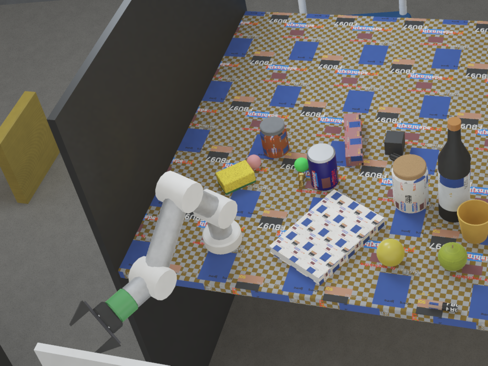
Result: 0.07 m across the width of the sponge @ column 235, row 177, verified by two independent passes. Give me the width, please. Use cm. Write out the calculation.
Real size = 7.0 cm (as stated)
No estimate is needed, so the answer is 7.0 cm.
